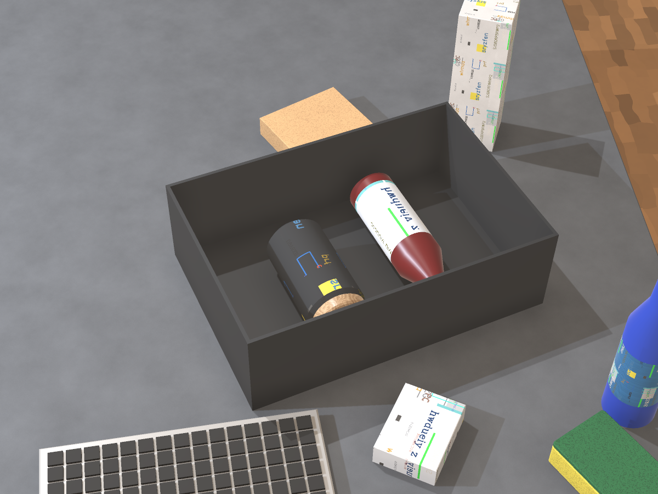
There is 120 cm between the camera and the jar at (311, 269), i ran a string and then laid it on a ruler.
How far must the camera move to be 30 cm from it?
90 cm.
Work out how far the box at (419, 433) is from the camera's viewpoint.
Approximately 110.6 cm.
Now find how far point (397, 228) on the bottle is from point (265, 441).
Approximately 30.5 cm.
